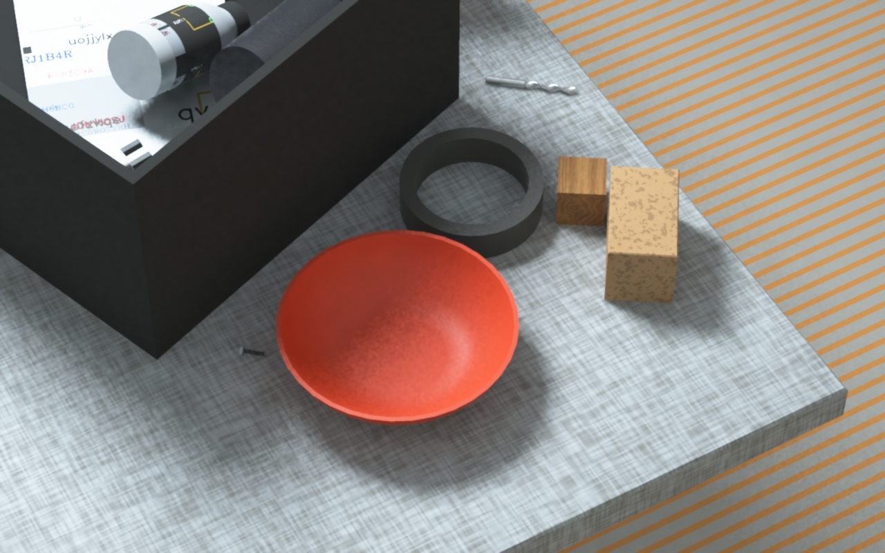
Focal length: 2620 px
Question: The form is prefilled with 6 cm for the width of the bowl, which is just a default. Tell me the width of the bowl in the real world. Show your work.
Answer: Distance from the camera ≈ 164.1 cm
Endpoints: (276, 327), (518, 327)
Size in the image = 518 - 276 = 242 px
Physical size = distance from the camera × size in the image / focal length = 164.1 × 242 / 2620 = 15.2 cm
